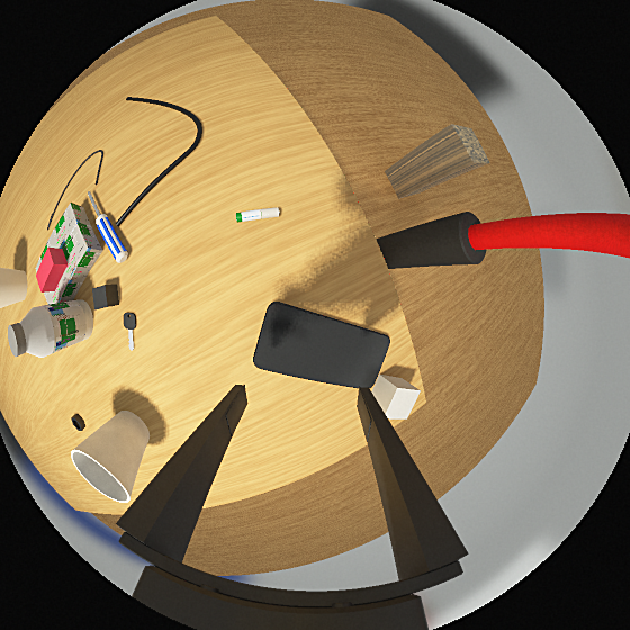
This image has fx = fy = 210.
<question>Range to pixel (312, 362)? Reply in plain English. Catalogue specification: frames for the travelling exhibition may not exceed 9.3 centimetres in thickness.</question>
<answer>Roughly 22.7 centimetres from the viewpoint.</answer>
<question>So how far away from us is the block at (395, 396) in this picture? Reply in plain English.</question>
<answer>That's 22.3 centimetres.</answer>
